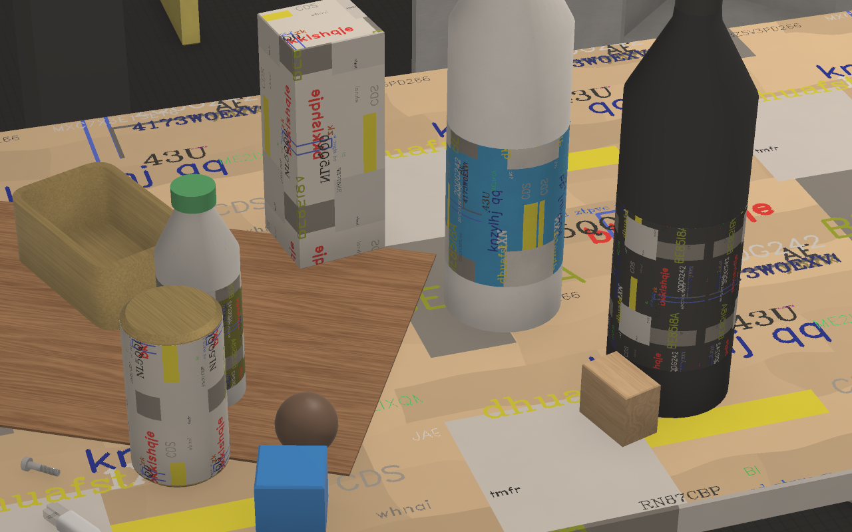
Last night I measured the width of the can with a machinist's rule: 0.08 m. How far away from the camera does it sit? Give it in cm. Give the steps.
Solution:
Actual size = 8.0 cm (as stated)
Opposite edges: (125, 389), (226, 383)
Size in the image = sqrt((226 - 125)^2 + (389 - 383)^2) = 101 px
Focal length ≈ 2120 px
Distance from the camera = focal length * actual size / size in the image = 2120 * 8.0 / 101 = 167.9 cm
